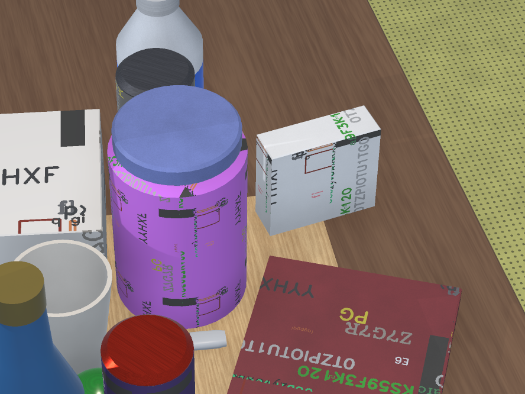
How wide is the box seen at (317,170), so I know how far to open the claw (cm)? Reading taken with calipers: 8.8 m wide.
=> It looks closer to 8.8 cm, so I'd double-check that 8.8 m.
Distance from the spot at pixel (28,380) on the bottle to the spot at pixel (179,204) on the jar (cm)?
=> ~20.5 cm.
